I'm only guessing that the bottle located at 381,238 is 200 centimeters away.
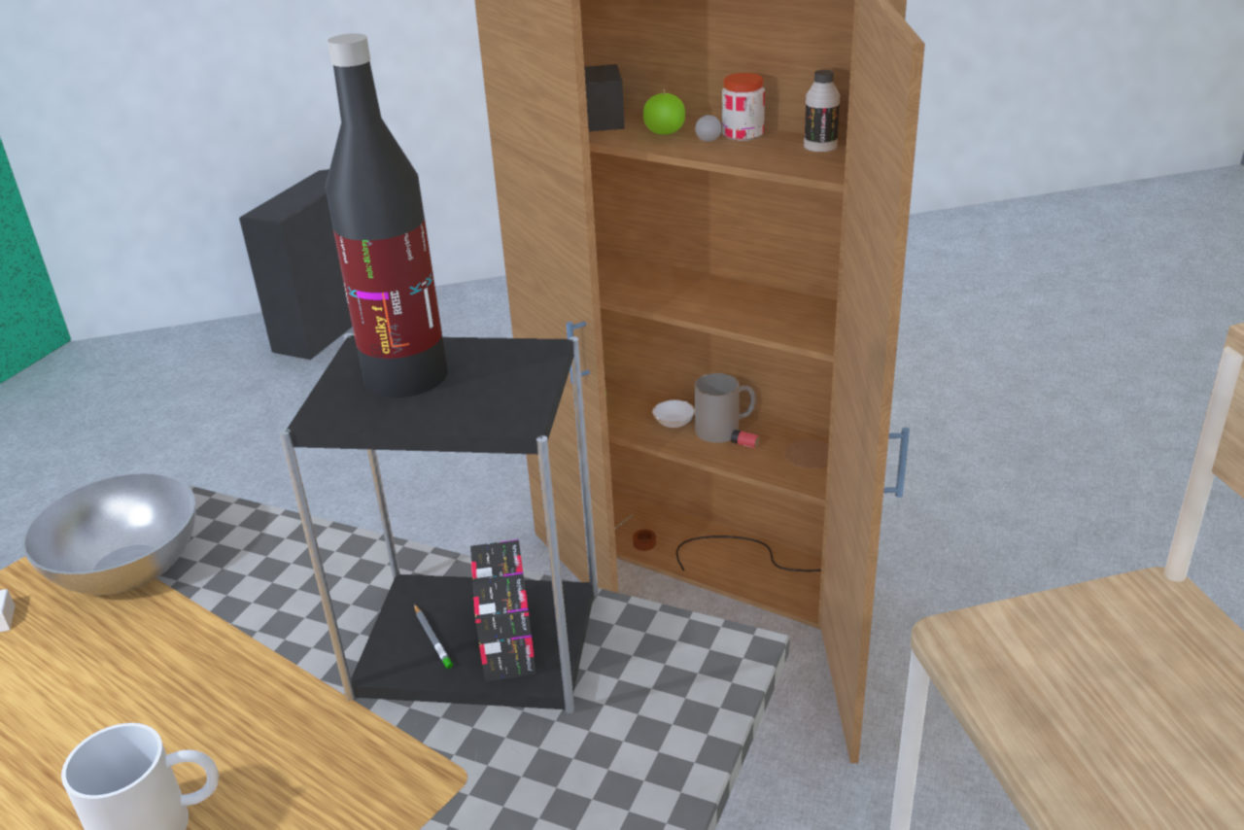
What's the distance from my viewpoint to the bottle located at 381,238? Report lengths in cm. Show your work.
Physical size ≈ 30.5 cm
Edges: (349, 34), (404, 396)
Size in pixels = √((404 − 349)² + (396 − 34)²) = 366 px
Focal length ≈ 1150 px
Distance = focal length × physical size ÷ size in pixels = 1150 × 30.5 ÷ 366 = 95.8 cm
